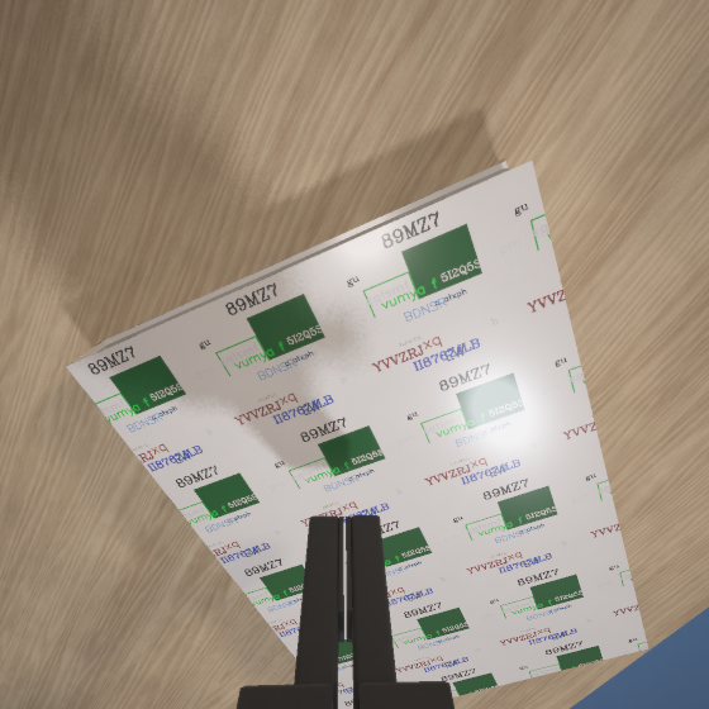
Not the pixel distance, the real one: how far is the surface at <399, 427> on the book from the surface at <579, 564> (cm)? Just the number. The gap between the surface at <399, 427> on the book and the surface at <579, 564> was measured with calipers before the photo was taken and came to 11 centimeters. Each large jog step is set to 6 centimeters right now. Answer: 11
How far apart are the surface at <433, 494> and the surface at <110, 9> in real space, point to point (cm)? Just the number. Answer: 20
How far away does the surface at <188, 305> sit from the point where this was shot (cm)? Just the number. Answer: 16
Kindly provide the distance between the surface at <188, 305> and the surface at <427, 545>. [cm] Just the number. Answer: 14
